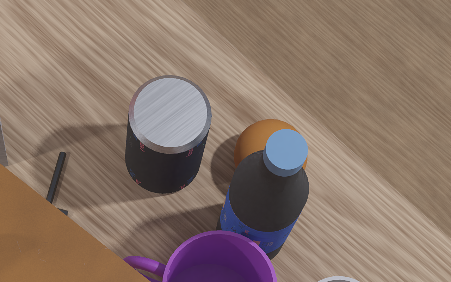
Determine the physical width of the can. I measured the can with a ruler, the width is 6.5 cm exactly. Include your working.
Actual size ~ 6.5 cm (your figure)
There's nothing to calculate: the width is 6.5 cm.
